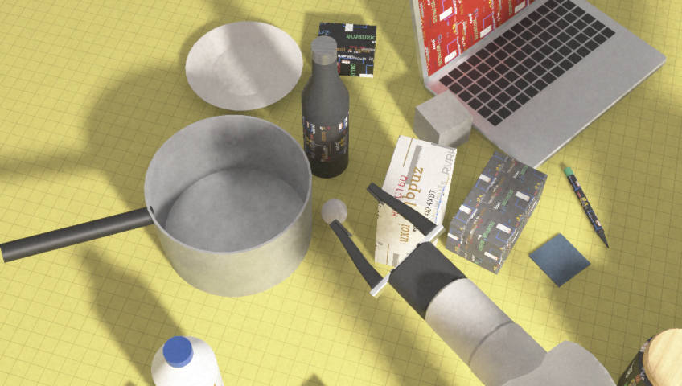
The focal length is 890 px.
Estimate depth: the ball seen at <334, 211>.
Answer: About 113.7 cm from the camera.
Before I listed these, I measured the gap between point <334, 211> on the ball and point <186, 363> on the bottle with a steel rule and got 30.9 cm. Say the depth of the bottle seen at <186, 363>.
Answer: It's 91.3 cm away.
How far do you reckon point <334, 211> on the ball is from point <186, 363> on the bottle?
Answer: Based on your figure, 30.9 cm.
